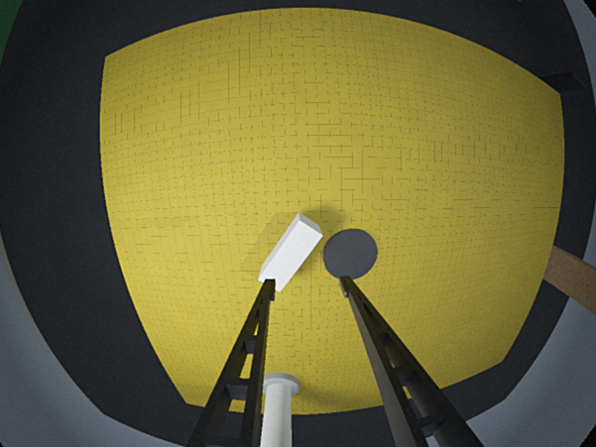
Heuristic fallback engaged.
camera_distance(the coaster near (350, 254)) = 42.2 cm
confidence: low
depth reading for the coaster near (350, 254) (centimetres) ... 34.1
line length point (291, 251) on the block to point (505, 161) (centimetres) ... 44.5
